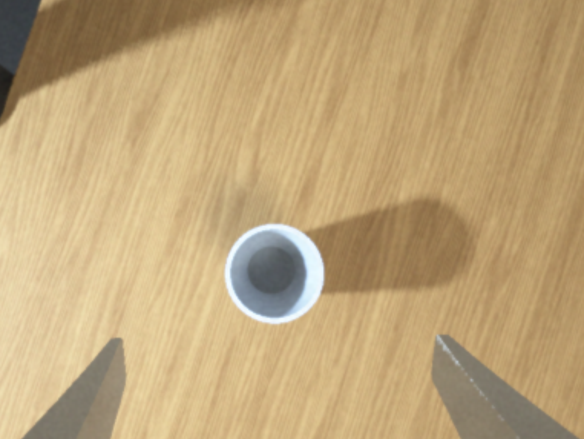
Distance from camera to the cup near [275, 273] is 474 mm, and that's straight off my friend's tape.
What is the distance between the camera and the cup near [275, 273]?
The z-distance from the camera to the cup near [275, 273] is 474 mm.
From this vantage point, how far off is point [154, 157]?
Measured from the camera, point [154, 157] is 479 mm away.
